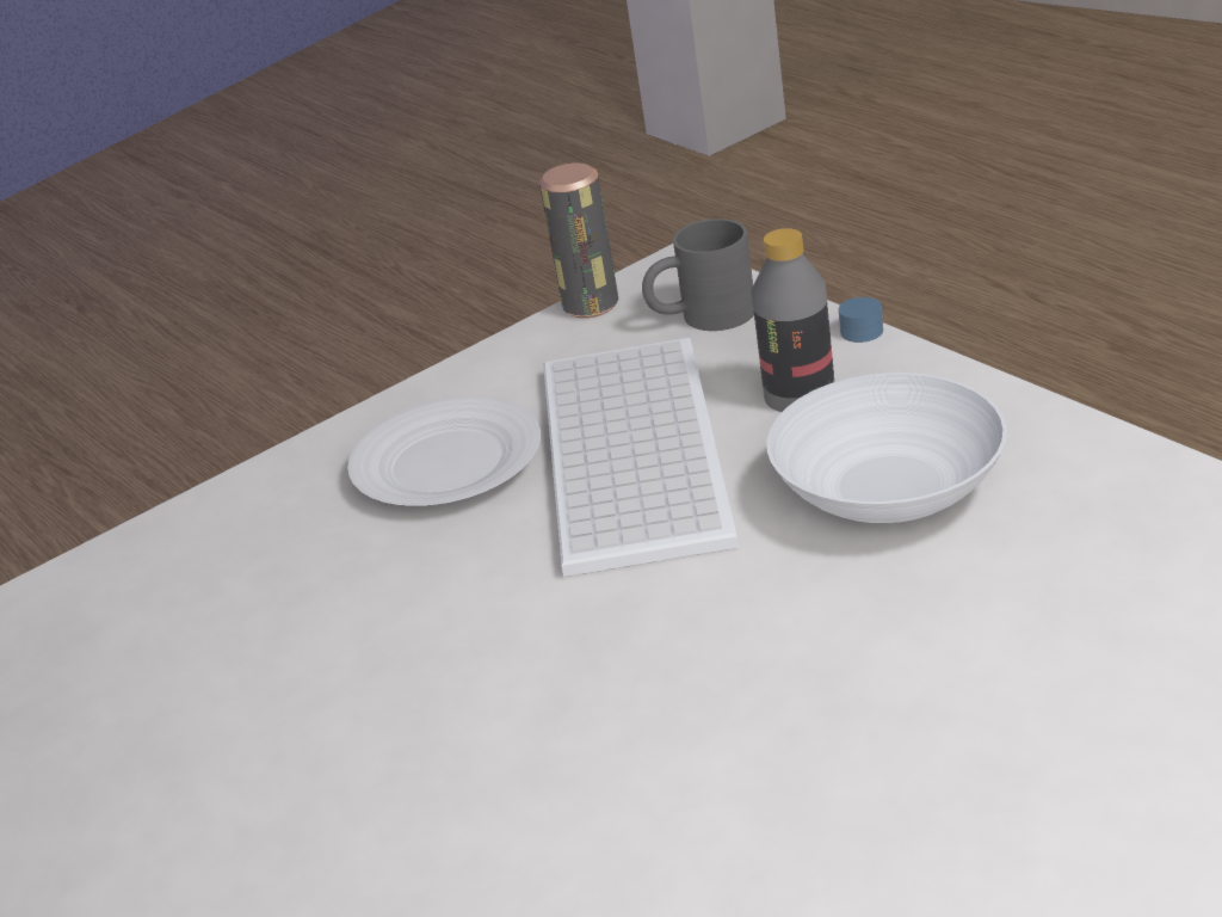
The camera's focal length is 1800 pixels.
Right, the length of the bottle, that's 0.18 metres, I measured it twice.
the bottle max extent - 0.18 metres
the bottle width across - 0.07 metres
